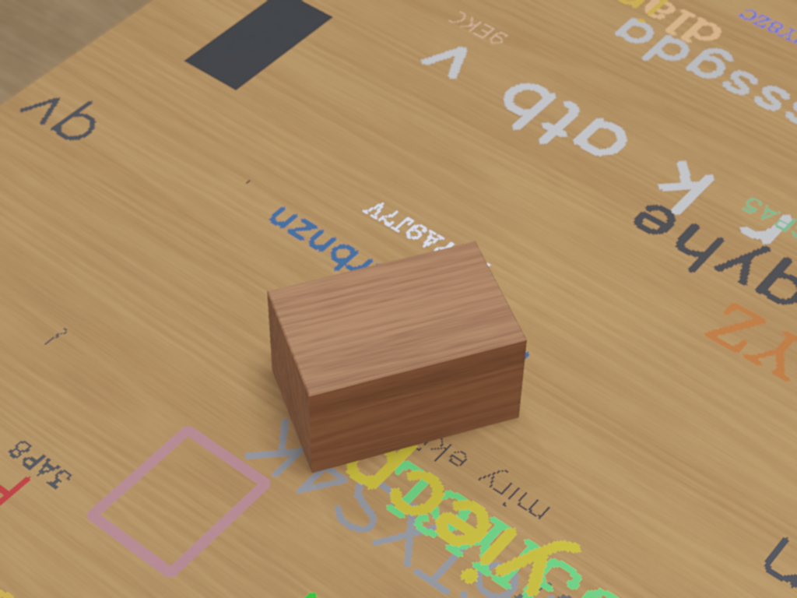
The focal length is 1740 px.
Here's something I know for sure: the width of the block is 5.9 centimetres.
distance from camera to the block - 38.5 centimetres
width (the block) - 5.9 centimetres
